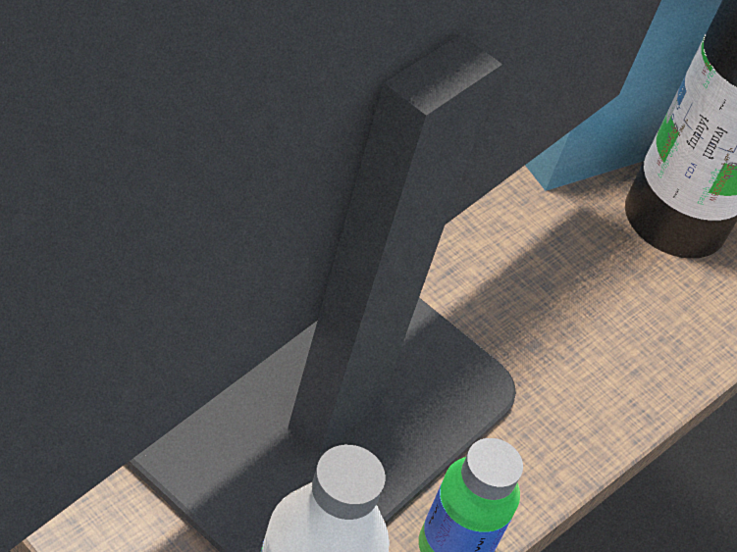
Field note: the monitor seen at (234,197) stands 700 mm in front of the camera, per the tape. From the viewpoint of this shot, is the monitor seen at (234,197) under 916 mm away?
yes
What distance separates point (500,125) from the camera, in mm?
931 mm
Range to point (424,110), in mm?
738 mm
